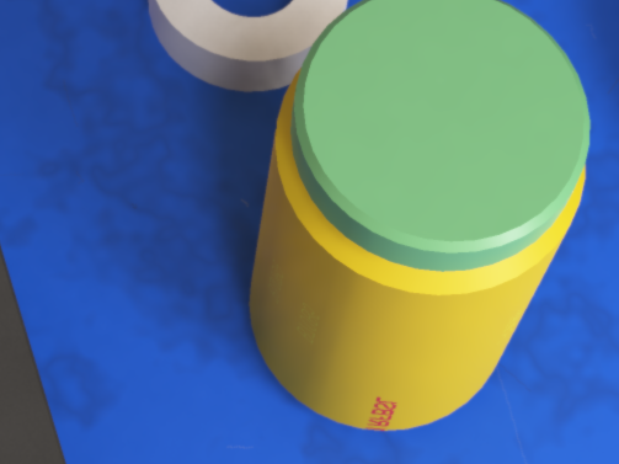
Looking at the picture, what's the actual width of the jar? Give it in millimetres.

The jar: about 74 mm.

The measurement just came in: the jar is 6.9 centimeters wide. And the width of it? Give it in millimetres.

The stated value is 69 mm.

